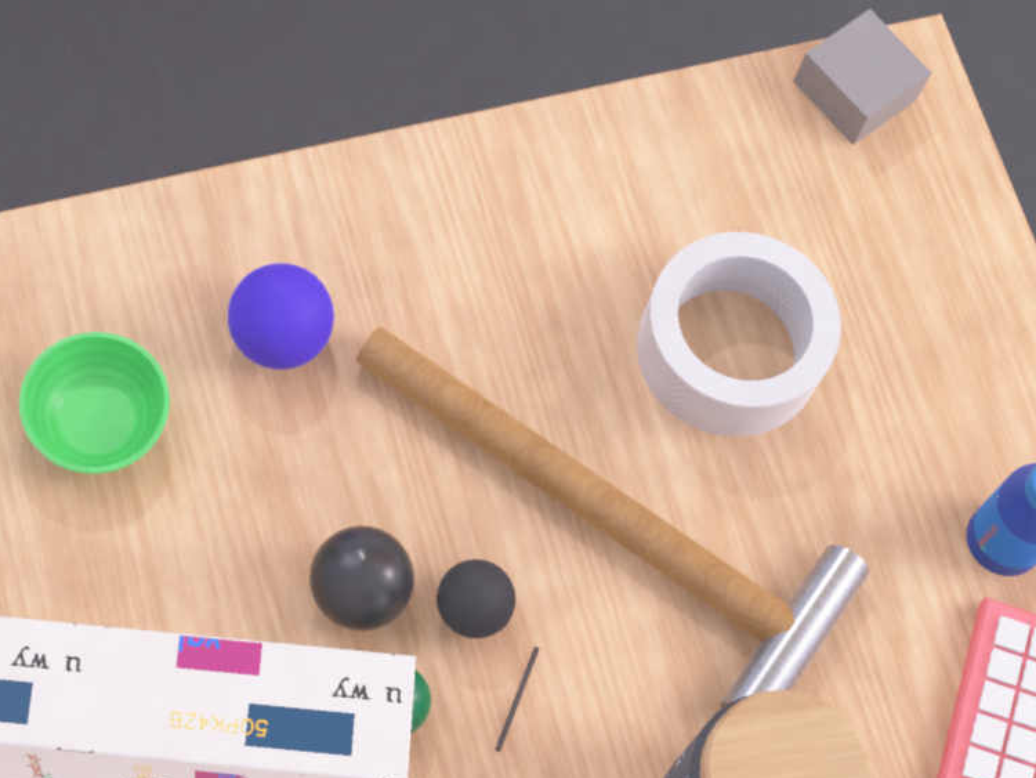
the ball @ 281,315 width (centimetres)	6
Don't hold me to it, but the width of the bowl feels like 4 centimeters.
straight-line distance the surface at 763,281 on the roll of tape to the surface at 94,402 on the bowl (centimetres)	39
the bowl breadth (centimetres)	8
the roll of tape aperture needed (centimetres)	10
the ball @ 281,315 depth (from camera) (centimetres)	128
